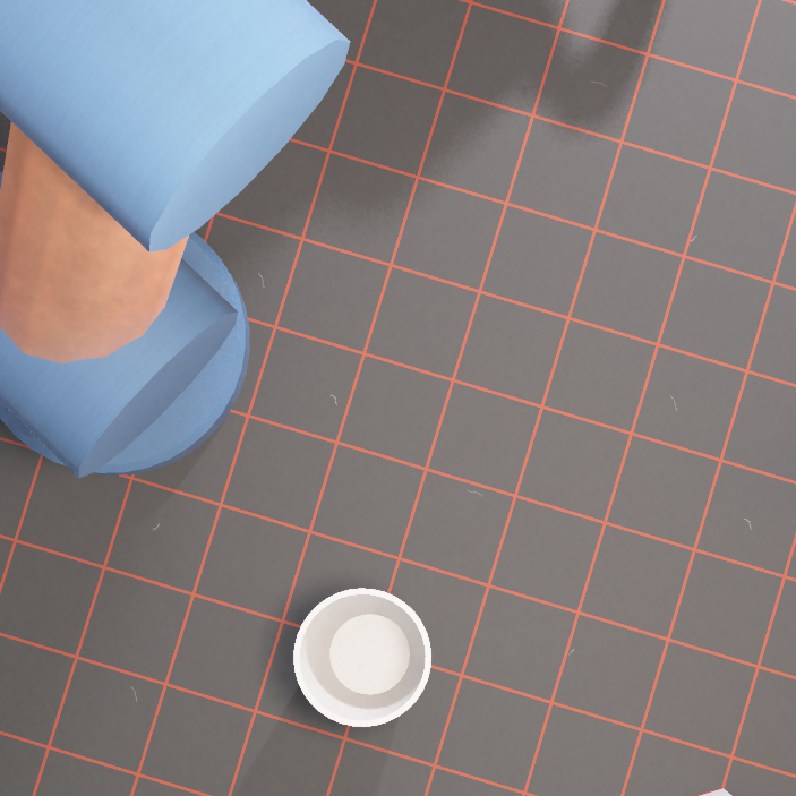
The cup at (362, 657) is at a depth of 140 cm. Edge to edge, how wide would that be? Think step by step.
Depth = 140.0 cm (as stated)
Edges: (313, 705), (410, 608)
Size in the image = sqrt((410 - 313)^2 + (705 - 608)^2) = 137 px
Focal length: about 2700 px
Actual size = depth * size in the image / focal length = 140.0 * 137 / 2700 = 7.1 cm
